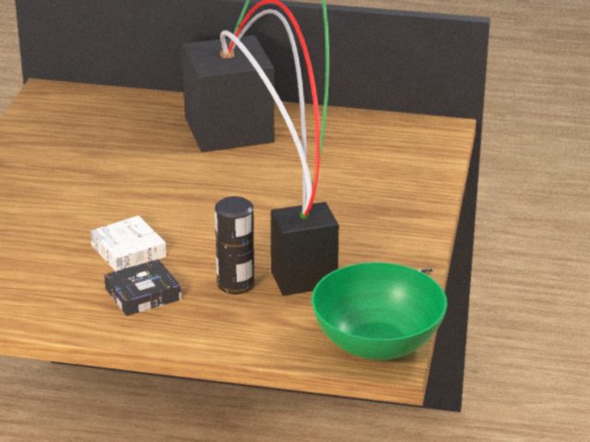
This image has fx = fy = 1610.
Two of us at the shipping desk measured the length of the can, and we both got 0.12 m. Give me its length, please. 0.12 m.
